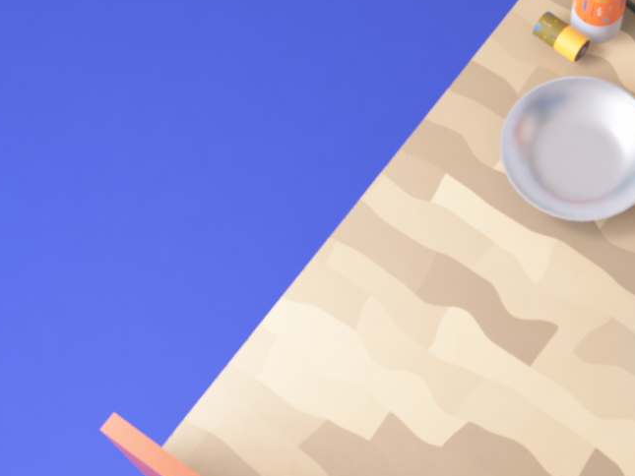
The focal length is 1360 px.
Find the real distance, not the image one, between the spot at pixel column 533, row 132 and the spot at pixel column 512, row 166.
6 cm

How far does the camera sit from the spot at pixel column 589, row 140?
154 cm

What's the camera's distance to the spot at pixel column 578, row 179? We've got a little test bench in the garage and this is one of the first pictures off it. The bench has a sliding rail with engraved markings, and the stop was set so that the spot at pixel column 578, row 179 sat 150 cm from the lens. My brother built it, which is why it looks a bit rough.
150 cm

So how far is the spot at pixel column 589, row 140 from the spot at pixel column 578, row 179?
5 cm

